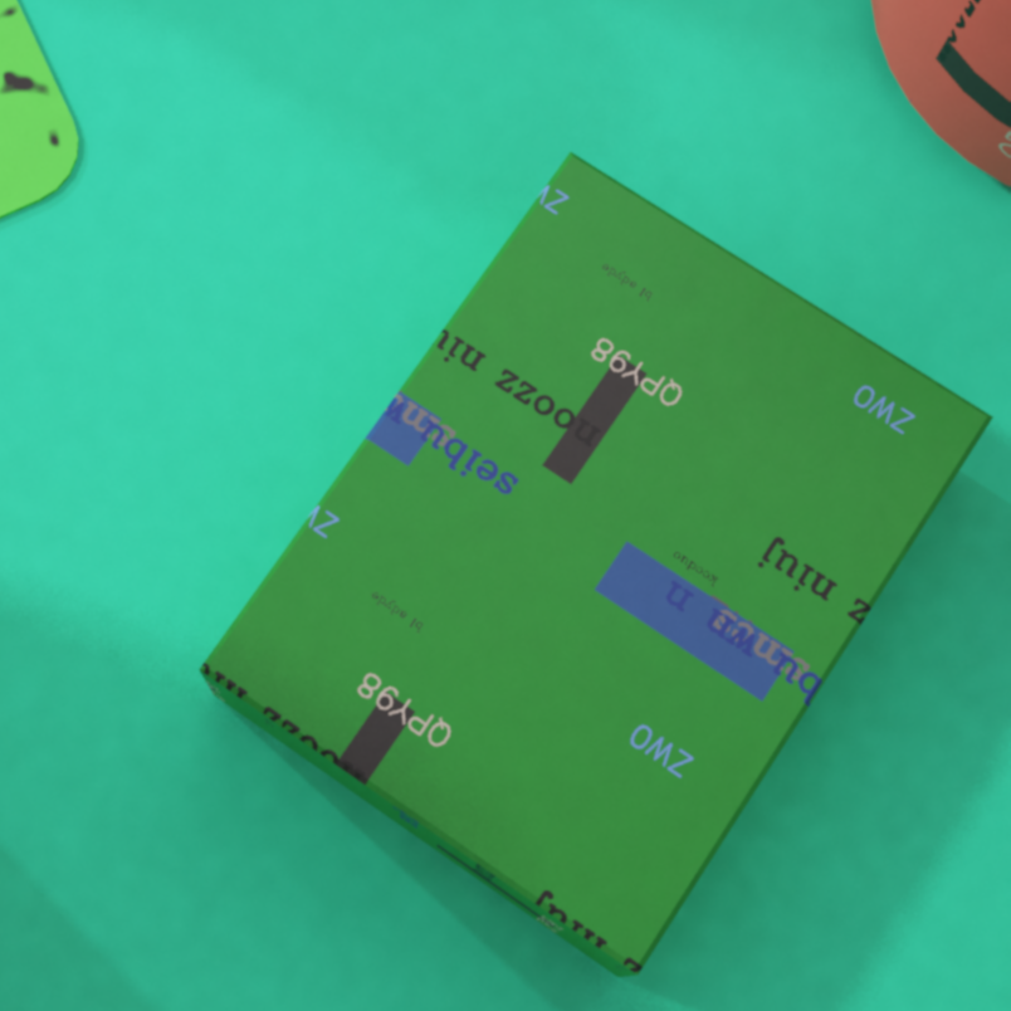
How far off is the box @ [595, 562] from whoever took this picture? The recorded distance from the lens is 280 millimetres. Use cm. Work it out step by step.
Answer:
Depth = 28.0 cm (given)
So the depth is 28.0 cm.
